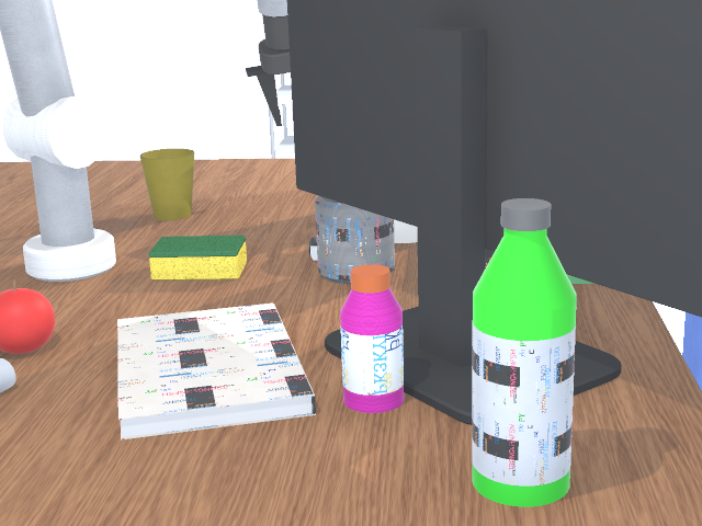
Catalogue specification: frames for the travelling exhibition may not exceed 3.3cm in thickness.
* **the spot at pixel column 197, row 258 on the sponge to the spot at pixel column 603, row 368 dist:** 46.9cm
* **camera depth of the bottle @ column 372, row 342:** 77cm
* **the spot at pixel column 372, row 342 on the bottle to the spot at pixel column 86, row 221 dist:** 49.1cm
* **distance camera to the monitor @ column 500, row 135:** 78.5cm
